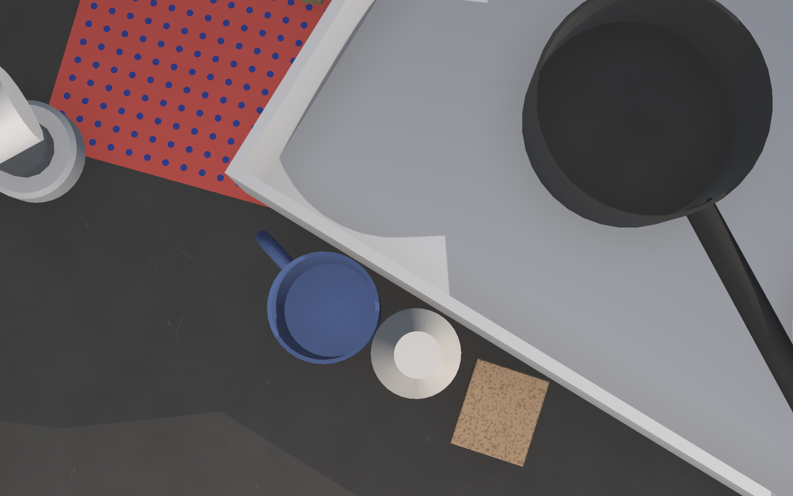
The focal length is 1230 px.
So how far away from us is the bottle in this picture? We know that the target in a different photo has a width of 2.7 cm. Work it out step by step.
Actual size ≈ 6.0 cm
Edges: (384, 321), (447, 385)
Apparent size = √((447 − 384)² + (385 − 321)²) = 90 px
Distance = focal length × actual size ÷ apparent size = 1230 × 6.0 ÷ 90 = 82.0 cm
